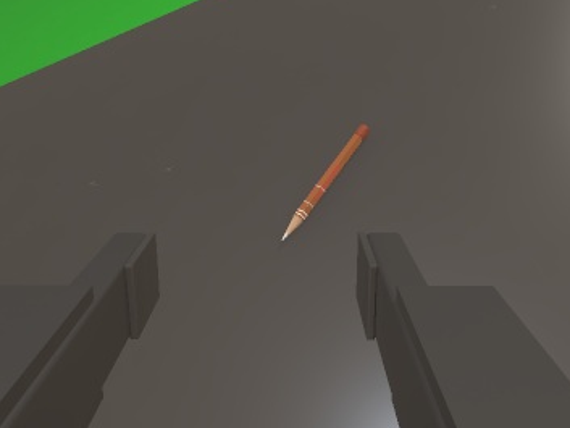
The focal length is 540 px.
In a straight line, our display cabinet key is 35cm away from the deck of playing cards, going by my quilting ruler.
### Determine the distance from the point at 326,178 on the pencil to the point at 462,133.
10cm

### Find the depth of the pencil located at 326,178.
38cm

